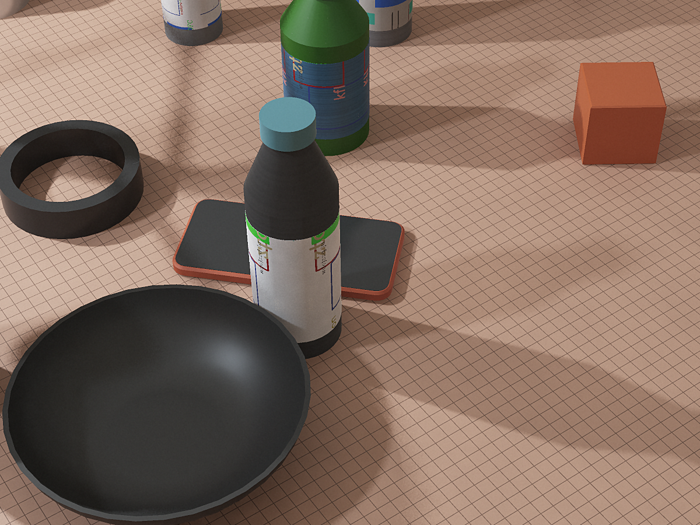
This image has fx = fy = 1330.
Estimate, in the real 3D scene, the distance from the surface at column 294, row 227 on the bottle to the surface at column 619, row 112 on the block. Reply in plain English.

About 282 mm, straight-line.

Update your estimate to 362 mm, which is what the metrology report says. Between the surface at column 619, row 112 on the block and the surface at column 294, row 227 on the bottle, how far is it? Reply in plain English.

Straight line: 362 mm.

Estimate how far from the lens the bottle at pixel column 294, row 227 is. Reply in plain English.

Depth: 928 mm.

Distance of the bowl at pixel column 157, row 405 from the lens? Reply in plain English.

987 mm from the camera.

